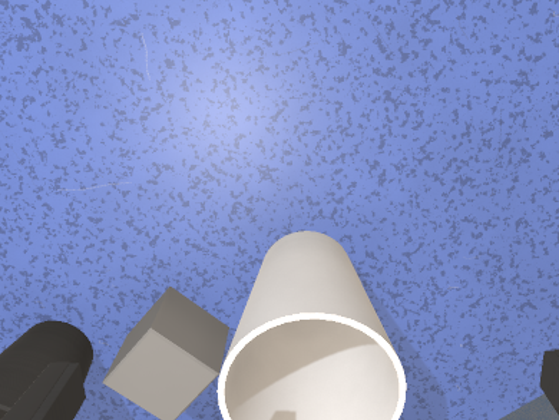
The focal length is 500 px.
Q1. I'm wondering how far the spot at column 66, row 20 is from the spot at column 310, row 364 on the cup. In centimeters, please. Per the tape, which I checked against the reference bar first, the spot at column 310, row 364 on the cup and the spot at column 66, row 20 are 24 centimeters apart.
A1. 24

